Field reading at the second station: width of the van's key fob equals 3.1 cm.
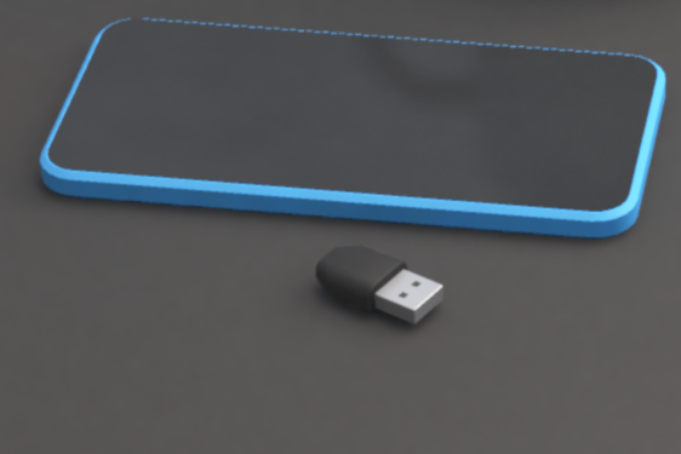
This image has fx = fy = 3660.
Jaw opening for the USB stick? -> Approximately 1.6 cm.
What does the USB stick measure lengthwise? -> Around 3.1 cm long.
